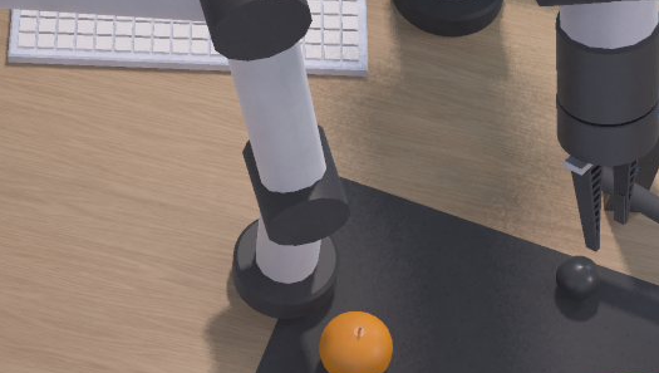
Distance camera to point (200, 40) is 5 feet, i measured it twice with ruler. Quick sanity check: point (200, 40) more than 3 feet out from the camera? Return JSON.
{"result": true}
